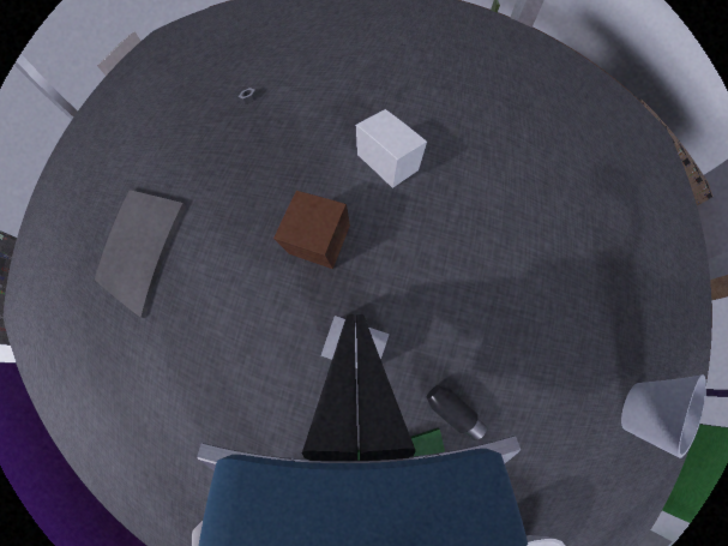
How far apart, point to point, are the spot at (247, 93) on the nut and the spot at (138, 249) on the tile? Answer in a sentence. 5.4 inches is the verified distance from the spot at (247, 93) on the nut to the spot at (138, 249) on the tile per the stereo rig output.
The 3D distance between the spot at (247, 93) on the nut and the spot at (138, 249) on the tile comes to 5.4 inches.
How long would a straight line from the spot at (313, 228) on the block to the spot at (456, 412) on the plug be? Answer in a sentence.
The direct distance between the spot at (313, 228) on the block and the spot at (456, 412) on the plug works out to 3.8 inches.
